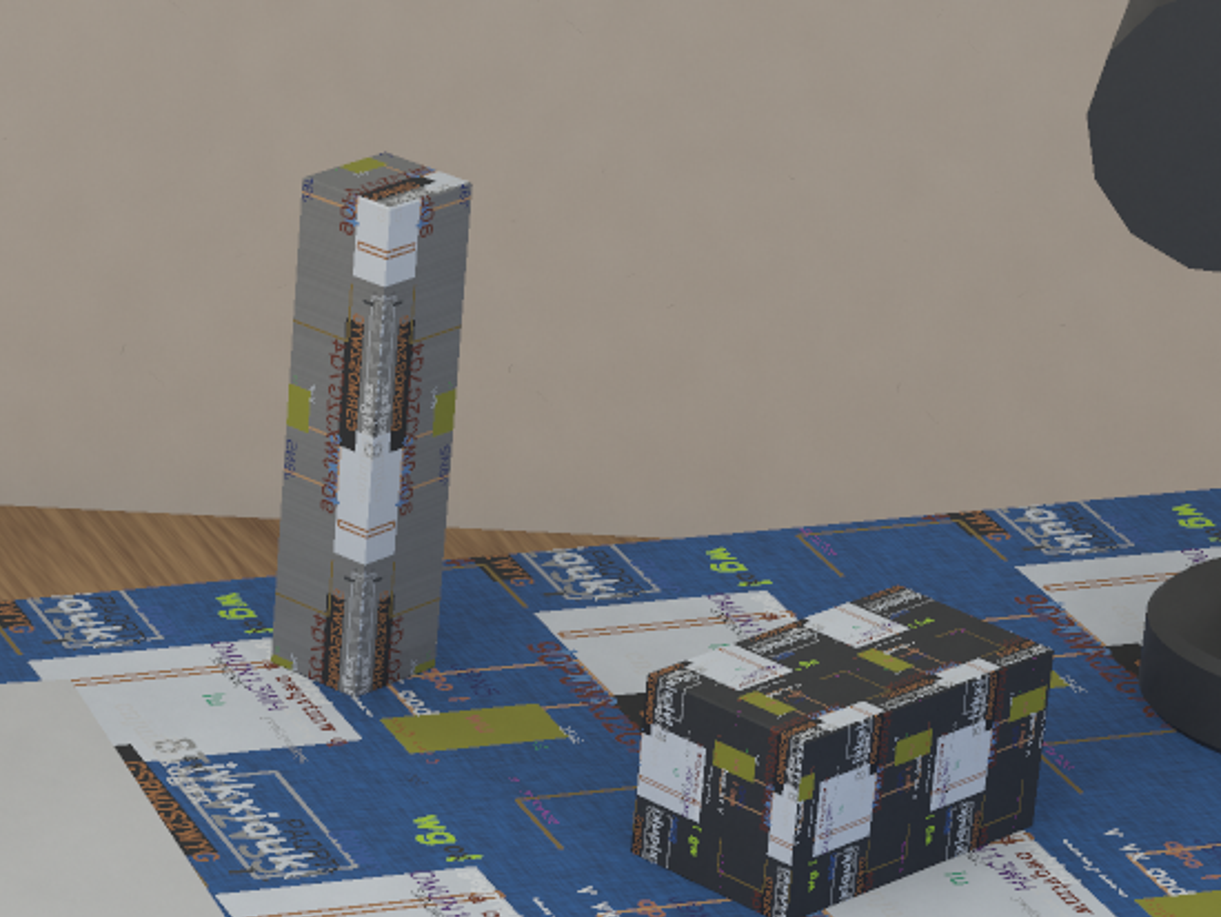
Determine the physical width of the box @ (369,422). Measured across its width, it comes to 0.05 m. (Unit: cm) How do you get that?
Physical span ≈ 5.0 cm (as stated)
So the width is 5.0 cm.
